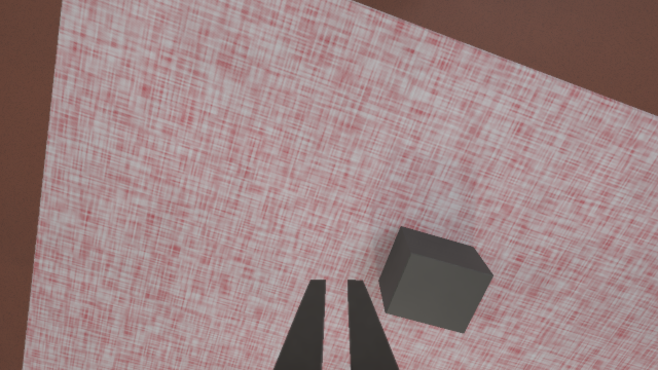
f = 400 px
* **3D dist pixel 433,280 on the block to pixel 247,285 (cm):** 17.3
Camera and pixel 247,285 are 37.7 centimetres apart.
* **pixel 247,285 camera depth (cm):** 37.7
